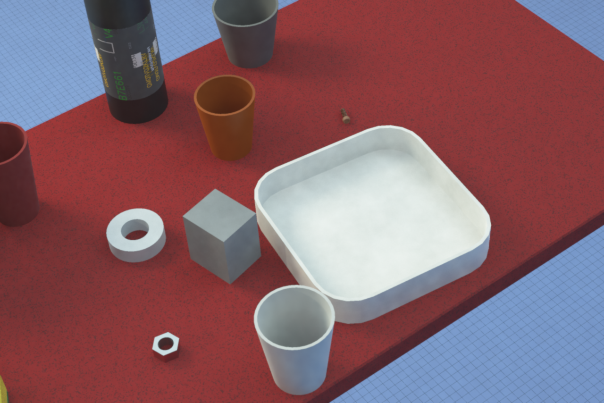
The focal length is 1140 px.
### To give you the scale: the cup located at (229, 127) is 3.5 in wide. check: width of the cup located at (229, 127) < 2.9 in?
no

